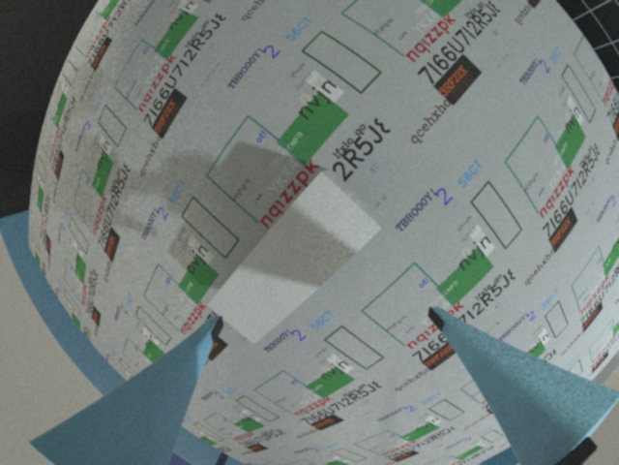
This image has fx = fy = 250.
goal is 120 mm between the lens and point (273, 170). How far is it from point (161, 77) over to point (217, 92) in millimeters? 62 mm
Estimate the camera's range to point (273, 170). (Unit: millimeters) 160 mm
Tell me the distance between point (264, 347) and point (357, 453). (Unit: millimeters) 223 mm
